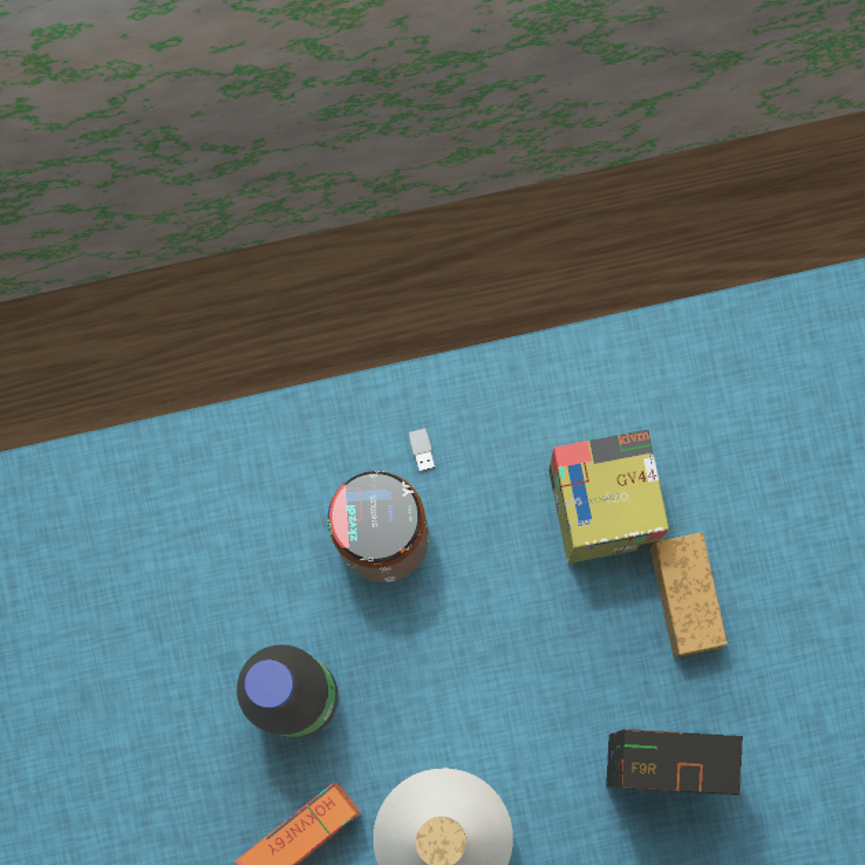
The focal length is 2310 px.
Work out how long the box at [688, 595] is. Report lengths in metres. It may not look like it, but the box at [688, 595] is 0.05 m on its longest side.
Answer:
0.05 m
